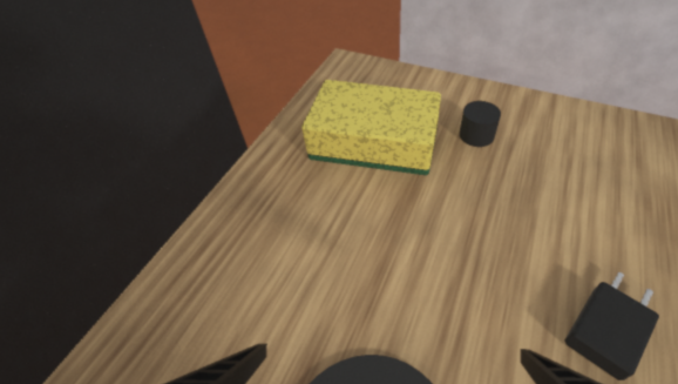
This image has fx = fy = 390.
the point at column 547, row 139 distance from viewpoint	33.7 centimetres
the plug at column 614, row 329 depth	20.4 centimetres
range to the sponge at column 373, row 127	31.2 centimetres
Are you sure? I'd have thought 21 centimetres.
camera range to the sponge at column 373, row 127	31.2 centimetres
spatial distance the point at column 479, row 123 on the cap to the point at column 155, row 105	40 centimetres
